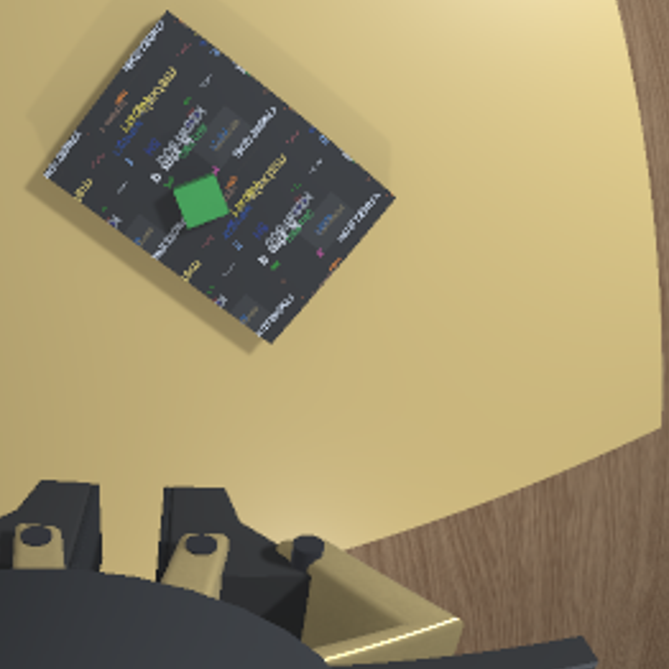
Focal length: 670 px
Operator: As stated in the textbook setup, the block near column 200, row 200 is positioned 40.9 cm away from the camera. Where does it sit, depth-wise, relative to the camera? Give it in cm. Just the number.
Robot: 40.9
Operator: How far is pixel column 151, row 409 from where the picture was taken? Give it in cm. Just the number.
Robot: 48.9
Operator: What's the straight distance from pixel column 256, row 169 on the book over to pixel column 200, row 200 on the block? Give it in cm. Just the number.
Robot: 4.3
